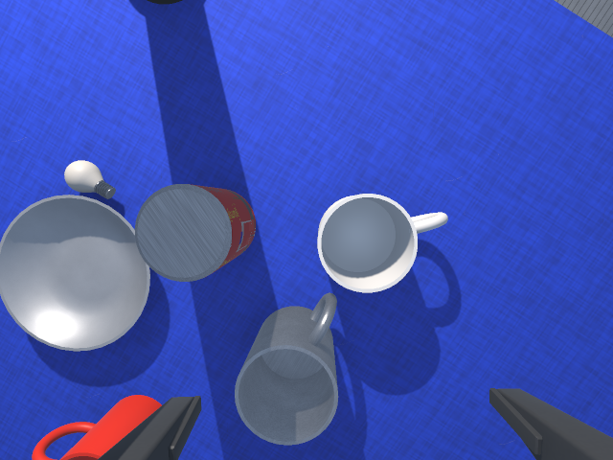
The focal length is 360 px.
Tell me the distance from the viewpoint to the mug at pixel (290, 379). The mug at pixel (290, 379) sits about 15 inches away.
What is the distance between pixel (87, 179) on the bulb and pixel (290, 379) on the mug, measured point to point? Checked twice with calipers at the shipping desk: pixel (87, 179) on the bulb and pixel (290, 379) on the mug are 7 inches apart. Straight line: 7 inches.
